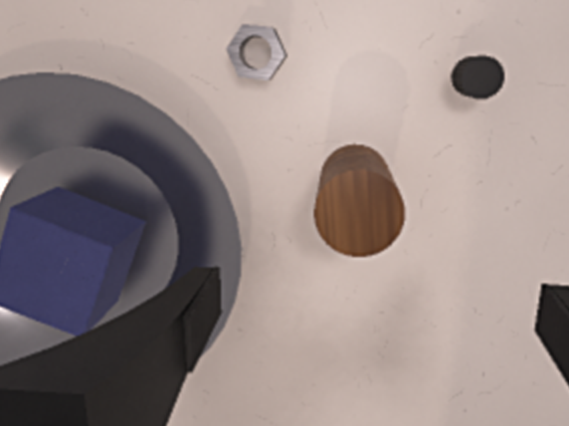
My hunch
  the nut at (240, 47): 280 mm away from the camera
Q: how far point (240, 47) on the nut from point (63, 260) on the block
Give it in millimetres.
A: 134 mm
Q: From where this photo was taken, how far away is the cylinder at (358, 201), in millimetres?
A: 207 mm
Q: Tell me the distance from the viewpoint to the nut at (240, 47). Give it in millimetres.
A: 249 mm
